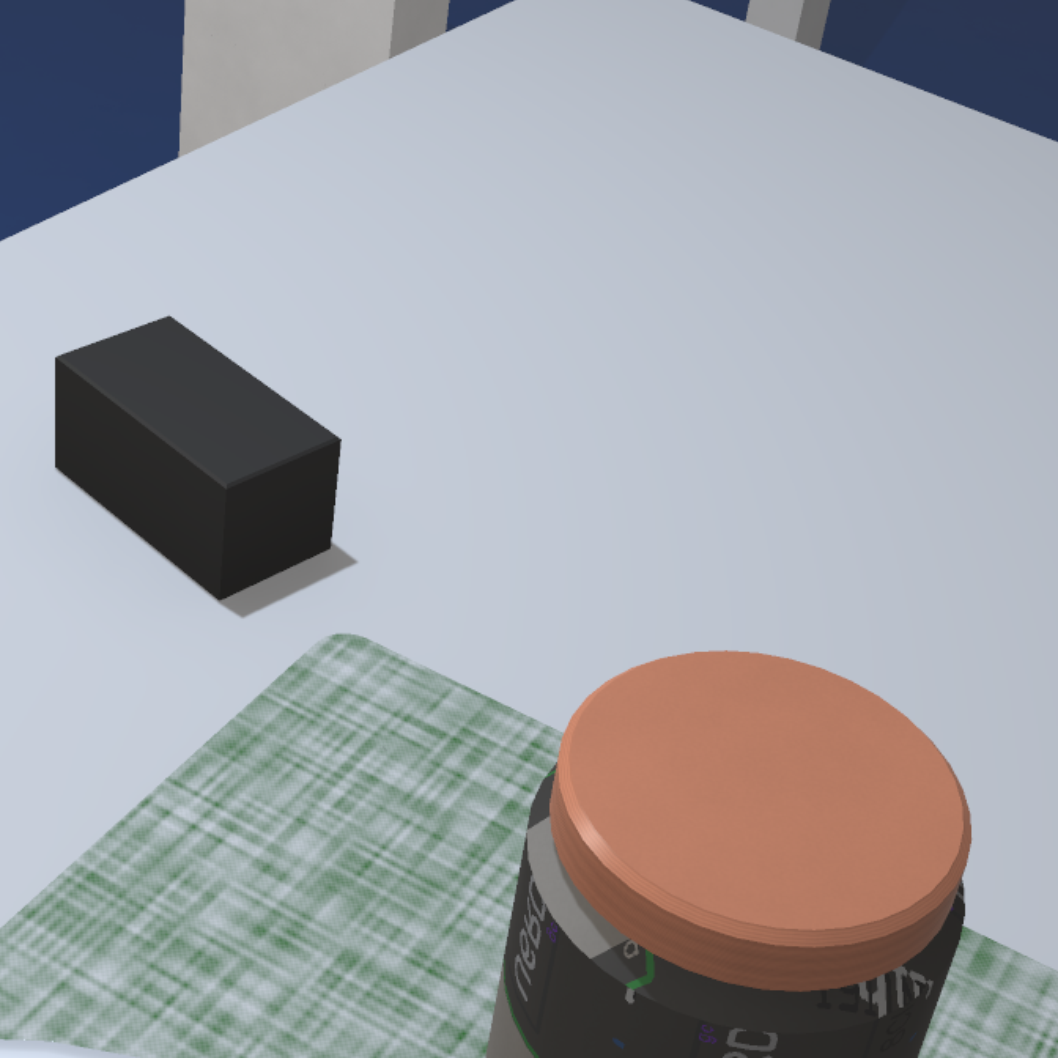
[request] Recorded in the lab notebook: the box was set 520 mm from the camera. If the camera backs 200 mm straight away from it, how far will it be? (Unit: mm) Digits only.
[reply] 720
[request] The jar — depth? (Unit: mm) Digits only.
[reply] 337
